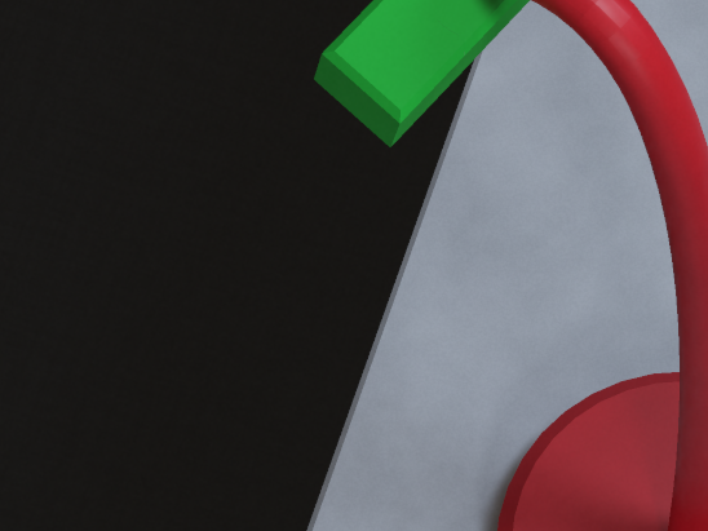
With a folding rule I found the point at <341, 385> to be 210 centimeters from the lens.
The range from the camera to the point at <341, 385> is 210 centimeters.
